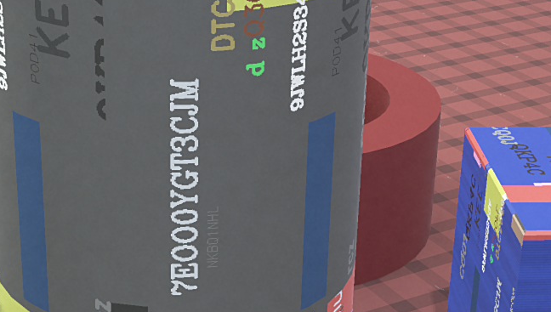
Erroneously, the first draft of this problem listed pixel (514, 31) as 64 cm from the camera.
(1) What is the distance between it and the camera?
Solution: 67.1 cm.
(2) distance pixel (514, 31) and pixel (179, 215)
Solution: 47.2 cm.
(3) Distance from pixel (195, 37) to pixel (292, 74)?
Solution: 2 cm.
